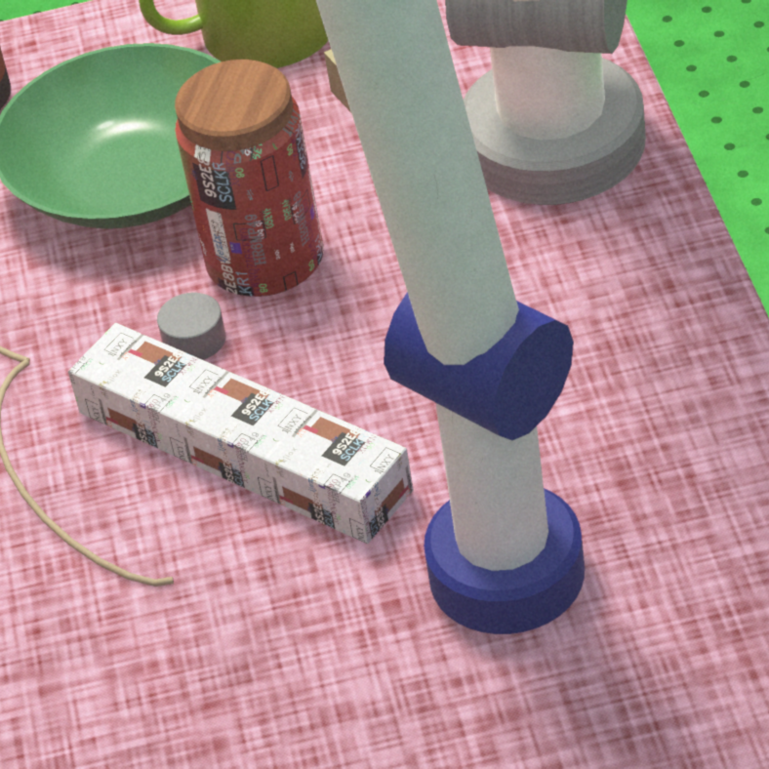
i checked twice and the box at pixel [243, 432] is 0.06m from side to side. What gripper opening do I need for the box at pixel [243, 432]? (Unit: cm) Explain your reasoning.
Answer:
Real span = 6.0 cm (as stated)
Answer: 6.0 cm
